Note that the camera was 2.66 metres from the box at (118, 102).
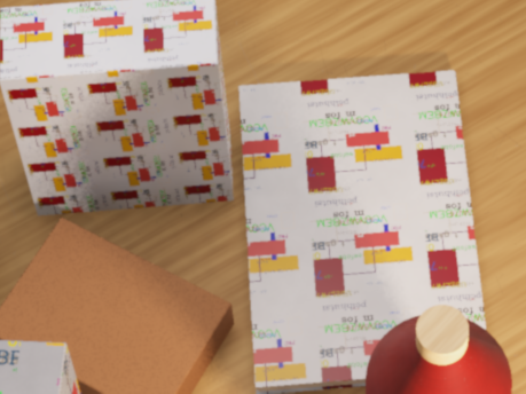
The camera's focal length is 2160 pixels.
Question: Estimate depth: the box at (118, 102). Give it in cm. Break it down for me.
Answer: Distance from the camera ≈ 266.0 cm (given)
No estimate is needed, so the answer is 266.0 cm.
